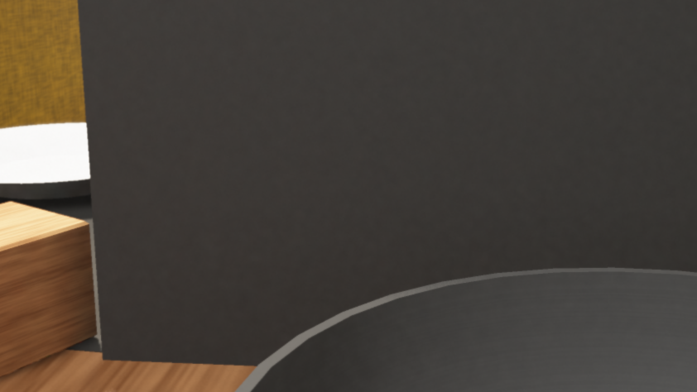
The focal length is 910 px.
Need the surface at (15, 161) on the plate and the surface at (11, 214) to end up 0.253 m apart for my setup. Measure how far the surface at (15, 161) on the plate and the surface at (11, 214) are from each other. roughly 0.303 m
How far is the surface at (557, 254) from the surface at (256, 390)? roughly 0.176 m
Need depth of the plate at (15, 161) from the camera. roughly 0.655 m
